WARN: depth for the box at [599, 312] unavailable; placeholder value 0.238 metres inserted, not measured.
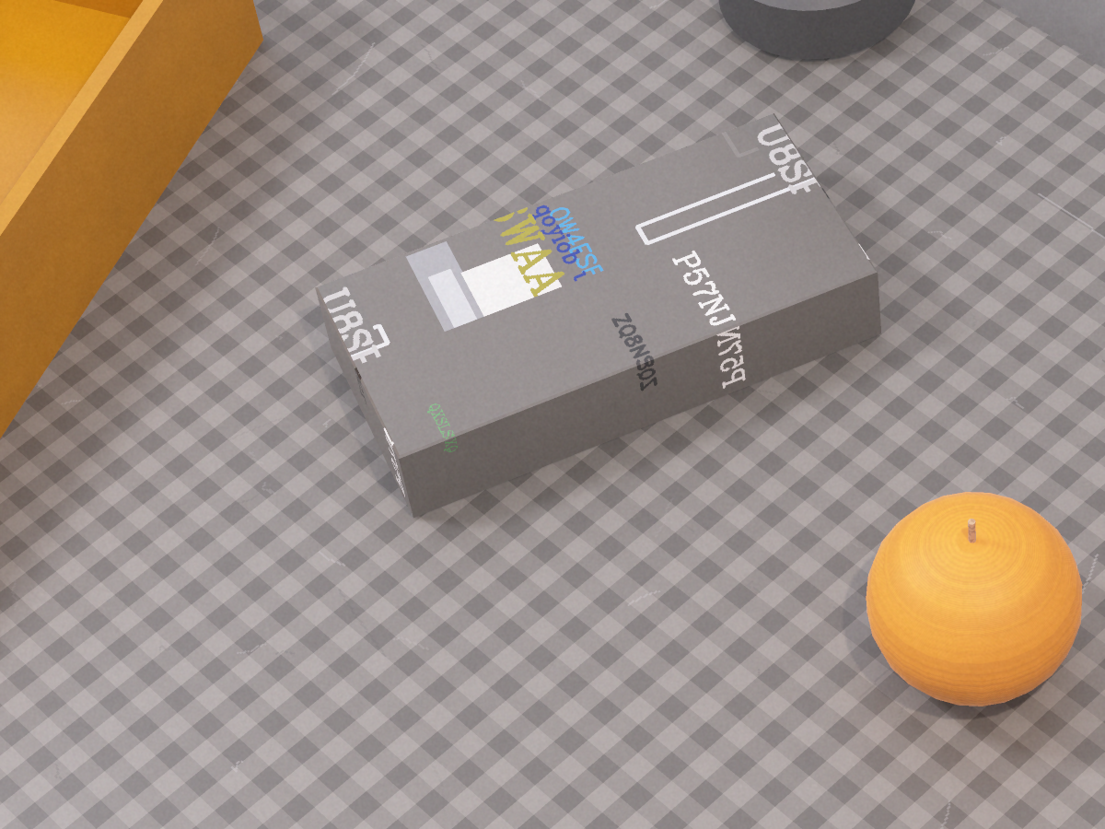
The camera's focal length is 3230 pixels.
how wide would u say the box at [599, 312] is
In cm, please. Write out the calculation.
Depth: about 120.5 cm
Edge pixels: (559, 195), (649, 424)
Size in the image = sqrt((649 - 559)^2 + (424 - 195)^2) = 246 px
Real size = depth * size in the image / focal length = 120.5 * 246 / 3230 = 9.2 cm
